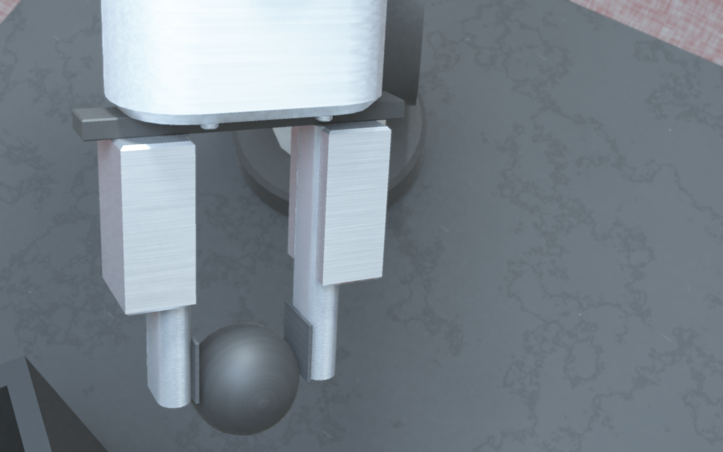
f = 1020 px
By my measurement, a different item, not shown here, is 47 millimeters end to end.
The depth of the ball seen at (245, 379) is 312 millimeters.
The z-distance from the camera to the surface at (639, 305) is 728 millimeters.
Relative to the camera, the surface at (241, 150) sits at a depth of 740 millimeters.
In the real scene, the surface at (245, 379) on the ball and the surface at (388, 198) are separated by 438 millimeters, point to point.
